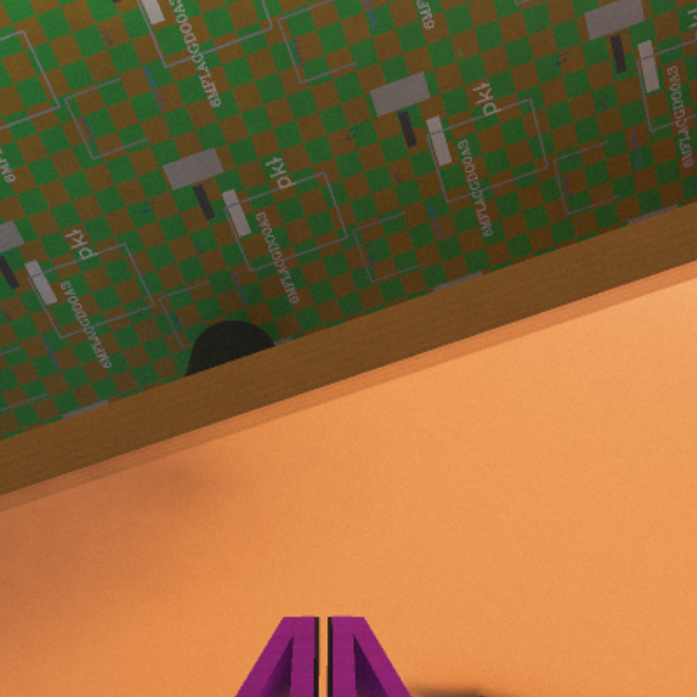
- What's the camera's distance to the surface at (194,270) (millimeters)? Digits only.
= 805
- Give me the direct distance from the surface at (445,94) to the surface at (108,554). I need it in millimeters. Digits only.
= 677
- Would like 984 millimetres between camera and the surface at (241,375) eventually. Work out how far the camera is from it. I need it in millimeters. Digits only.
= 151
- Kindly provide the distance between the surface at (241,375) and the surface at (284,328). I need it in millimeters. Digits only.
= 687
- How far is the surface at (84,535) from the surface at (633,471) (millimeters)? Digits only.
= 96
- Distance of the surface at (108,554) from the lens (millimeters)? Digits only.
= 144
